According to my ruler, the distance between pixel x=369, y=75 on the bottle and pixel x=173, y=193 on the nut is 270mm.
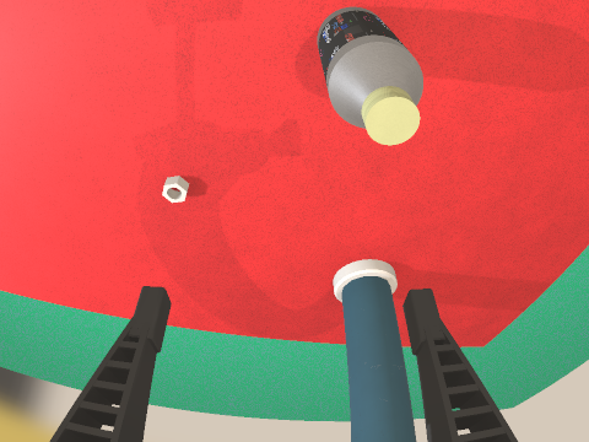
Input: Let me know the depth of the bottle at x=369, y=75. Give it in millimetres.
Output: about 191mm
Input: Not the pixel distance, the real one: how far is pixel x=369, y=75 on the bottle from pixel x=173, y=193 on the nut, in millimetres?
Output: 270mm
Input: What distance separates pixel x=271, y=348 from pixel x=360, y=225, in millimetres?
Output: about 2371mm
